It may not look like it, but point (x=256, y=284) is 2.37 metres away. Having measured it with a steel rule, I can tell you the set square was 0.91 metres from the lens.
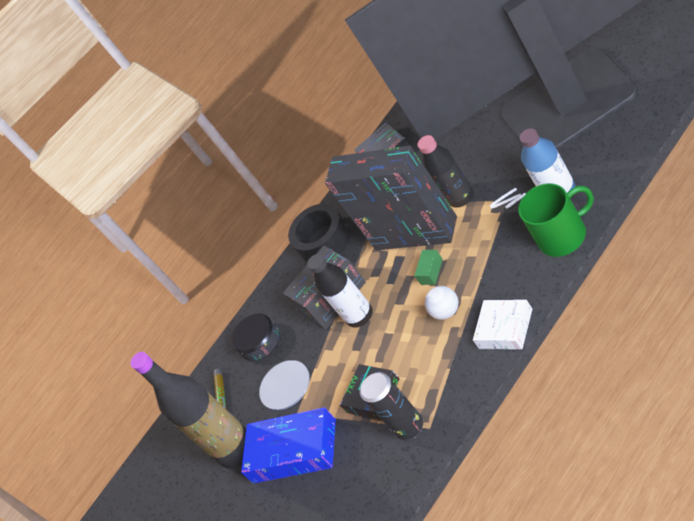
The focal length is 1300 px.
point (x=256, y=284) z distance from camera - 2.37 metres
